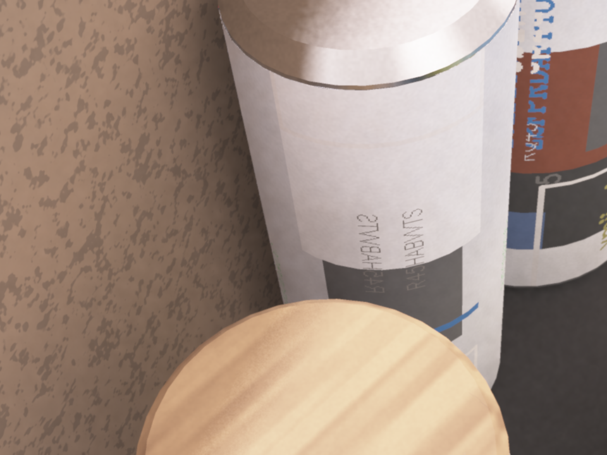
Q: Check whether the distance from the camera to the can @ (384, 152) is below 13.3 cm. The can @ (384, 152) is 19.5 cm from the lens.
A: no
